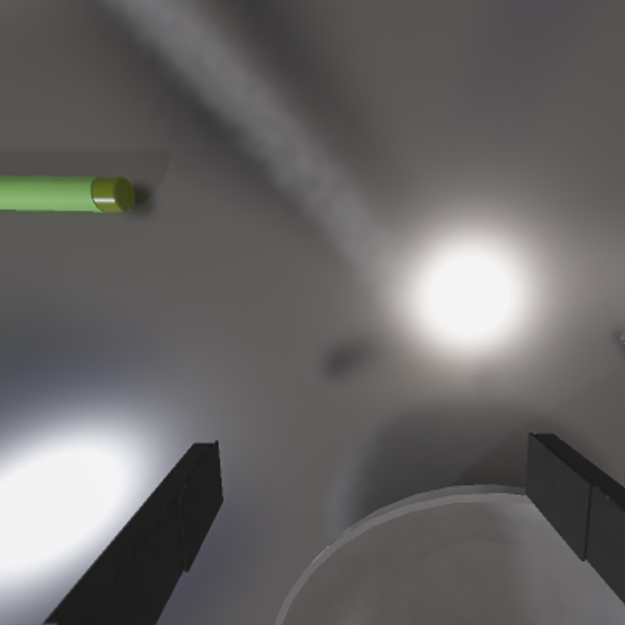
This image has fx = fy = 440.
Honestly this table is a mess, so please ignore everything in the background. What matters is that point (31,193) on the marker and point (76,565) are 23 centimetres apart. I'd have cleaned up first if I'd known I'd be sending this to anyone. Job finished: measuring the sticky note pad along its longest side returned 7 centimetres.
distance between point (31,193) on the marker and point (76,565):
23 centimetres
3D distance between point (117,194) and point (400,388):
18 centimetres
